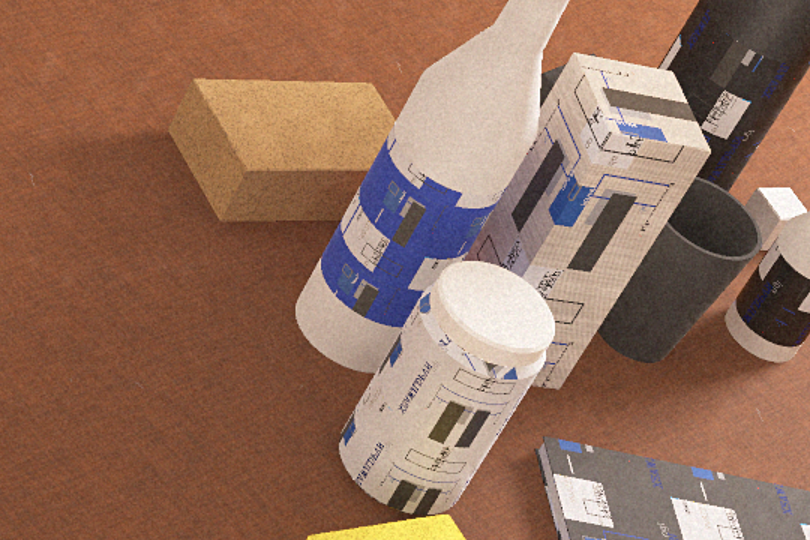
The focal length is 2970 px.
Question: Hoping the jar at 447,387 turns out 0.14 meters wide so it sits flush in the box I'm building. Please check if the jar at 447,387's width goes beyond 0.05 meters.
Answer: yes

